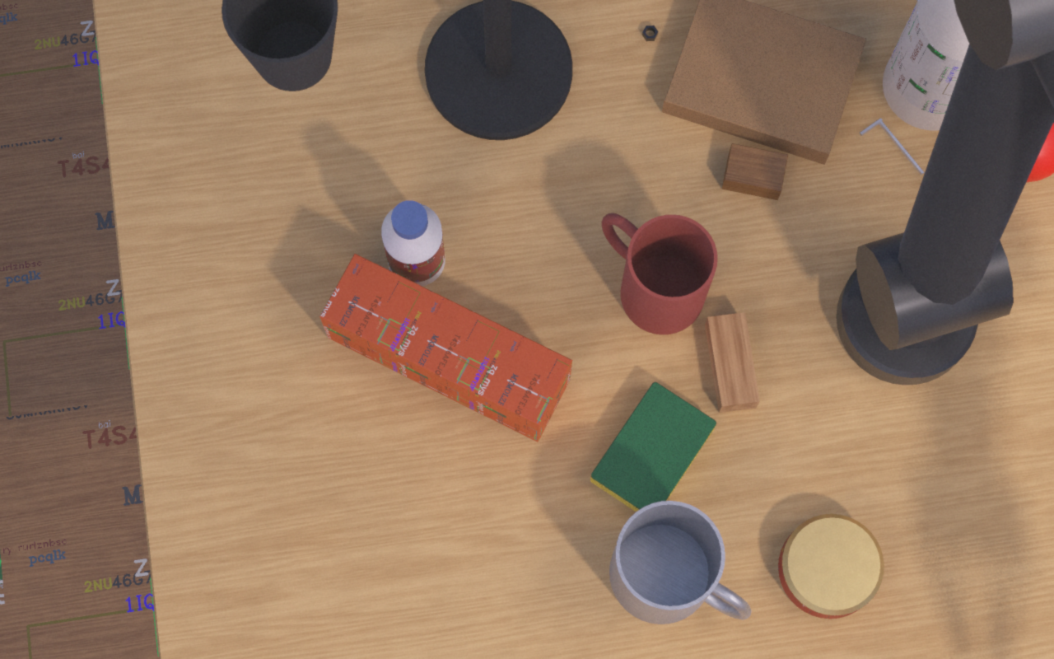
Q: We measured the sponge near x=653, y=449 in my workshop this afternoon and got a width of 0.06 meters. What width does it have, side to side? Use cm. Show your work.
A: Physical size: about 6.0 cm, as given
So the width is 6.0 cm.
